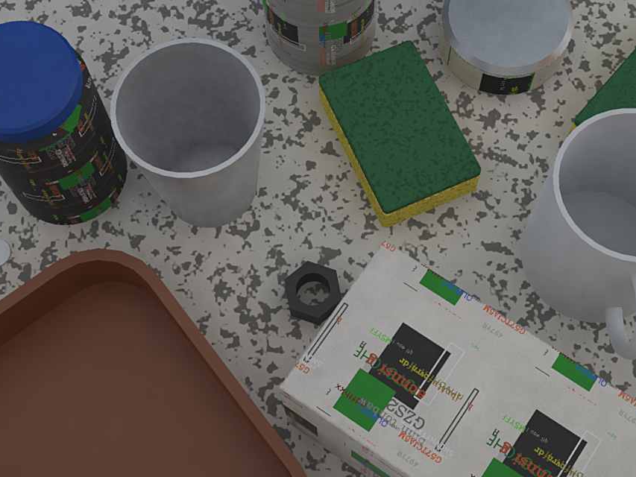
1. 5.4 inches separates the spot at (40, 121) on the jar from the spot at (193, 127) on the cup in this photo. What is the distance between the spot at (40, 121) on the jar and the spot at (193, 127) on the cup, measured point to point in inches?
5.4
